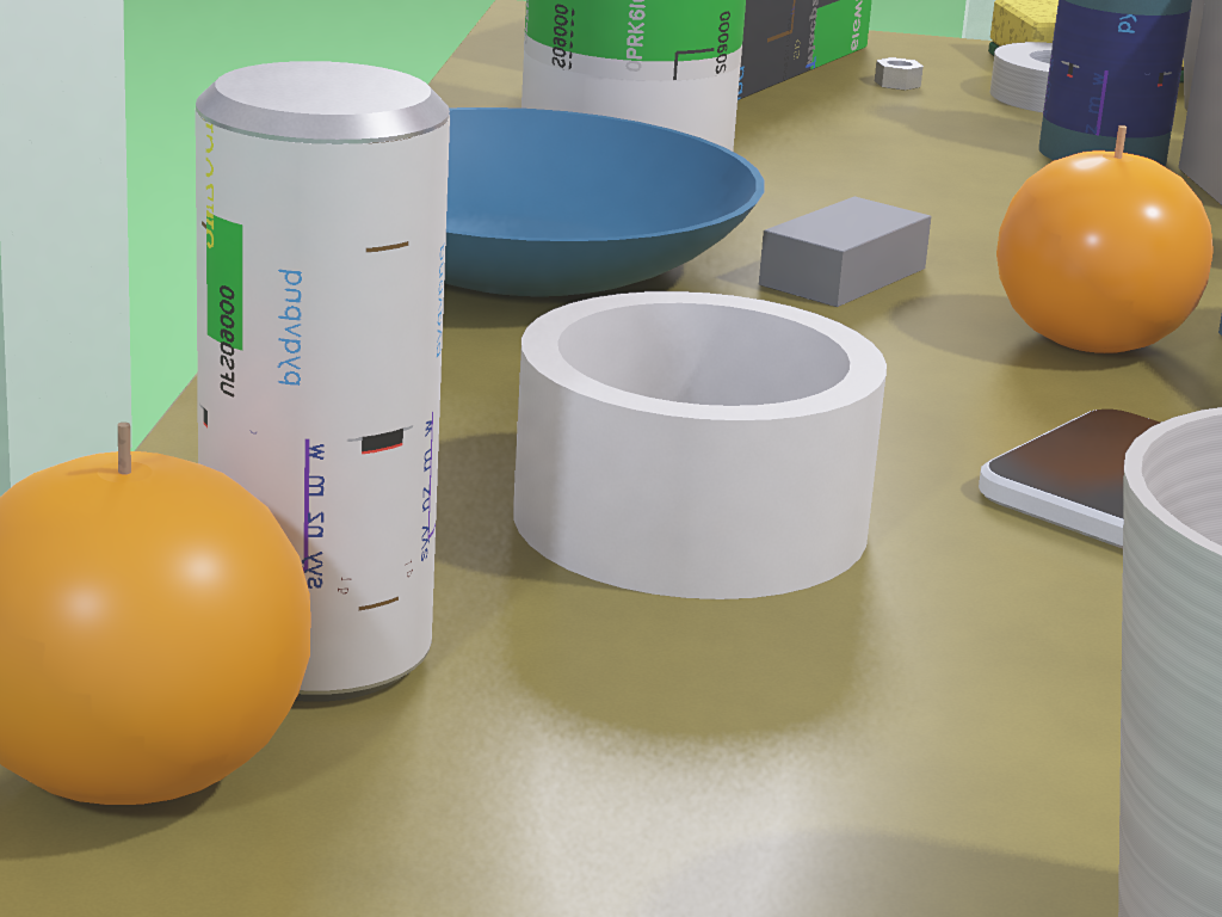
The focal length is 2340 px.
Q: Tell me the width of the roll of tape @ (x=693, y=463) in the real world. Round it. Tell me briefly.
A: Around 9 cm across.
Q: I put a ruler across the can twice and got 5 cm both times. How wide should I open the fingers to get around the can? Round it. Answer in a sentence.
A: That's given as 5 cm.
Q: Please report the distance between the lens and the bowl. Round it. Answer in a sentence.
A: The depth is 83 cm.
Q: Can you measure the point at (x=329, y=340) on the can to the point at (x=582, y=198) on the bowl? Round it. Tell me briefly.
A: 38 cm
